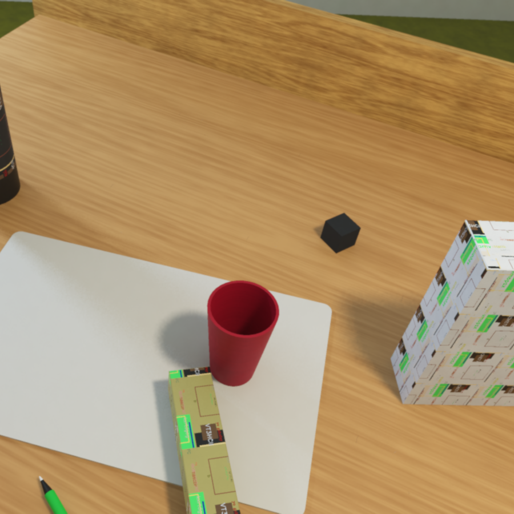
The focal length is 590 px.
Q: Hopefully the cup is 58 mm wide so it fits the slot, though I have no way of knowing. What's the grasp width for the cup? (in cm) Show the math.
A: Depth ≈ 55.4 cm
Edge pixels: (208, 333), (271, 333)
Size in pixels = 271 - 208 = 63 px
Physical size = depth × size in pixels / focal length = 55.4 × 63 / 590 = 5.9 cm
